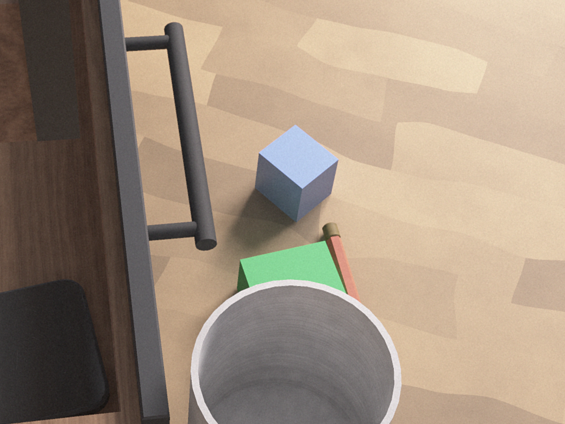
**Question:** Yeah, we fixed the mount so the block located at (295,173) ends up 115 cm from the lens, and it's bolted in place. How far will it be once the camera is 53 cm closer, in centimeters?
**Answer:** 62 cm

